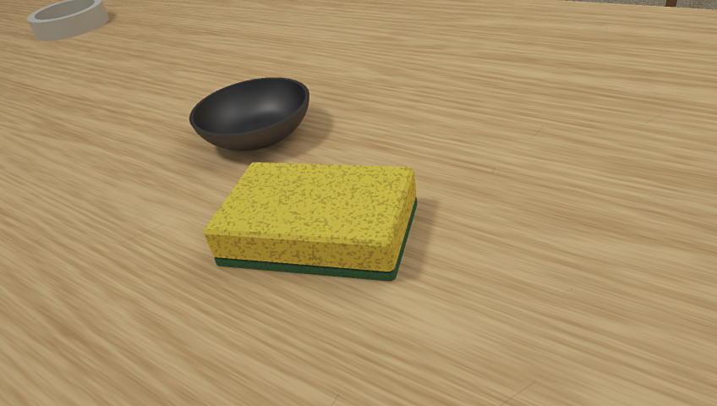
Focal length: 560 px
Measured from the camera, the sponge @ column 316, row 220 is 296 mm away.
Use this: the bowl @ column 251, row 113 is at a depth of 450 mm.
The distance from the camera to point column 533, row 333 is 250 mm.
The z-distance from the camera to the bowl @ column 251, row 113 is 450 mm.
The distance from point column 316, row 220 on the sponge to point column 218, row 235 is 53 mm.
